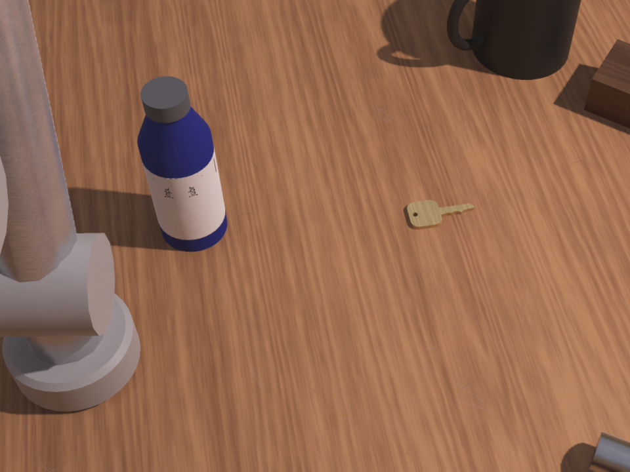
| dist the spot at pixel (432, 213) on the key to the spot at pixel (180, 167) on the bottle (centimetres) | 20 |
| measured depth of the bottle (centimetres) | 64.2 |
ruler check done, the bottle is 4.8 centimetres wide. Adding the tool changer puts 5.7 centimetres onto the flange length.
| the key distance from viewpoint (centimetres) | 74.5 |
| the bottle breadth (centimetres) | 4.8 |
